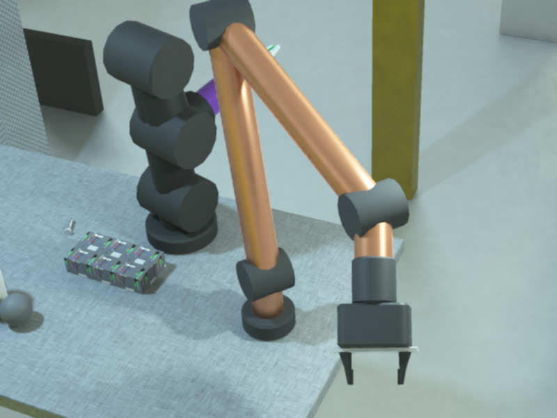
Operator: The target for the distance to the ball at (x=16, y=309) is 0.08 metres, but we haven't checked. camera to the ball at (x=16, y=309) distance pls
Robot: 1.79 metres
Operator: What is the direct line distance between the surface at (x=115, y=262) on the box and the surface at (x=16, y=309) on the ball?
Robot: 0.2 metres
